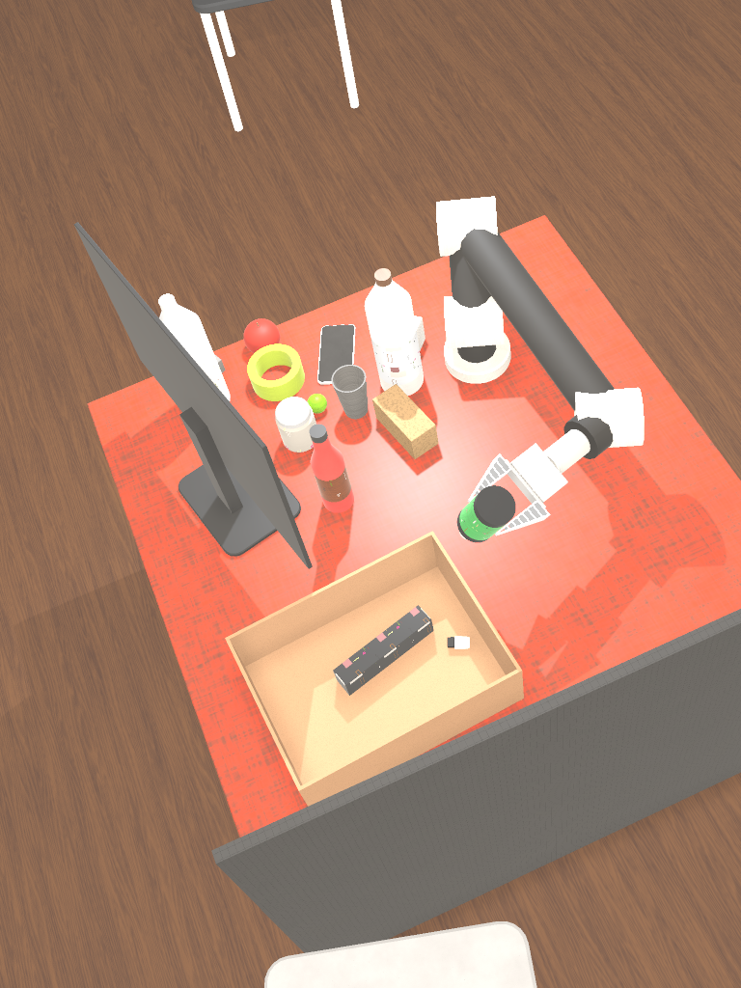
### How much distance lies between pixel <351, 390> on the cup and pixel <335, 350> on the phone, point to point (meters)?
Taking depth into account, pixel <351, 390> on the cup and pixel <335, 350> on the phone are 0.13 m apart.

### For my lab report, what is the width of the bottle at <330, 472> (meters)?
The bottle at <330, 472> has a width of 0.06 m.

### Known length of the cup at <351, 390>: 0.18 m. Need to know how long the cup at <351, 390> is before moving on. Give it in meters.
Along its longest axis, the cup at <351, 390> measures 0.18 m.

